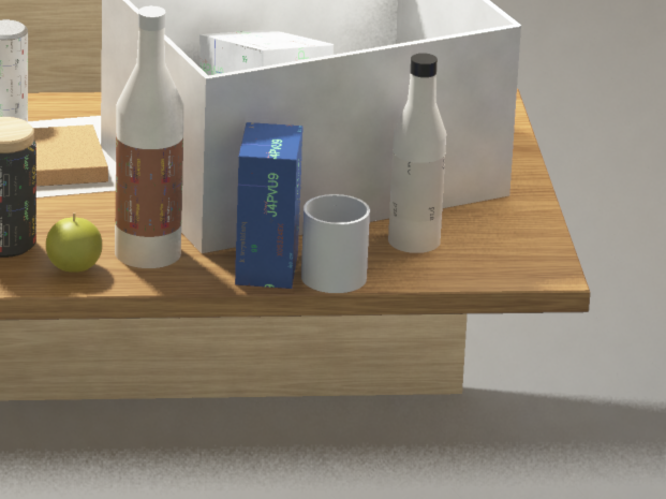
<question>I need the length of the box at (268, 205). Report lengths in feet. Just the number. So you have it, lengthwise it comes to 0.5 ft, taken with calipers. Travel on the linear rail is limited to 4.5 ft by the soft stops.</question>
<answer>0.5</answer>
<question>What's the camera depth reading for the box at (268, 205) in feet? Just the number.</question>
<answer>10.7</answer>
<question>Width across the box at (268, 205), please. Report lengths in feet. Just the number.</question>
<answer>0.2</answer>
